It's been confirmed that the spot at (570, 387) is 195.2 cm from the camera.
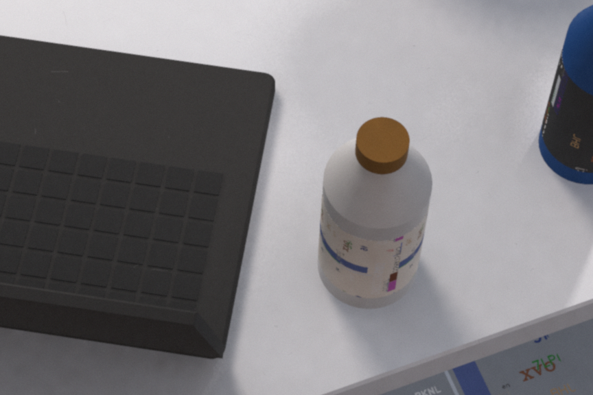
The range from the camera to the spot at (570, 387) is 195.2 cm.
